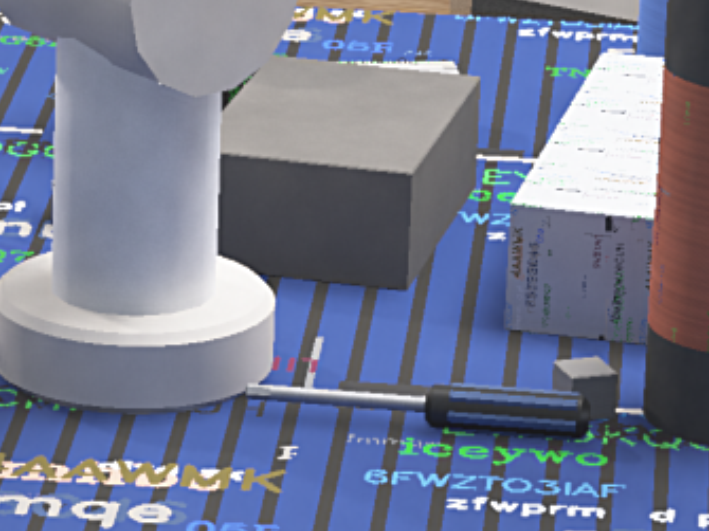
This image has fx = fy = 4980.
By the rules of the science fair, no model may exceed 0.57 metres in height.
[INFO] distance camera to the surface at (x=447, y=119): 2.23 metres
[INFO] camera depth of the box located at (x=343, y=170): 2.16 metres
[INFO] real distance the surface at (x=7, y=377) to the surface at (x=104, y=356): 0.05 metres
